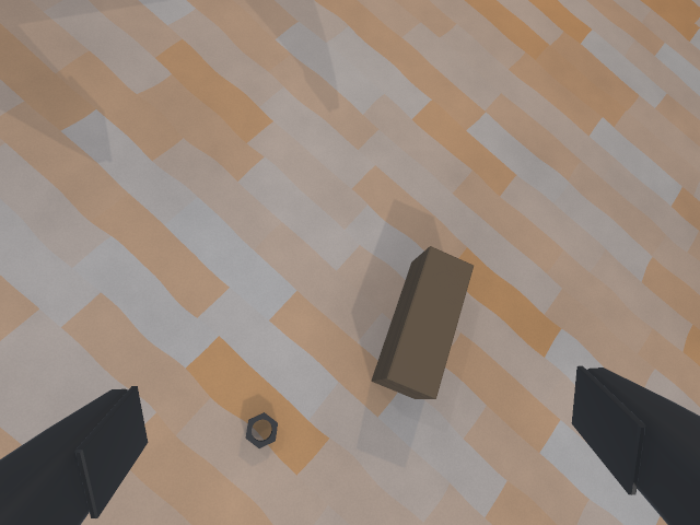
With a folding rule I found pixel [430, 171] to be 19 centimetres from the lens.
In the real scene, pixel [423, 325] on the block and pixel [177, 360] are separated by 8 centimetres, point to point.
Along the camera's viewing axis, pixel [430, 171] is 19 centimetres out.
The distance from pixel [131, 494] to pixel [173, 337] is 5 centimetres.
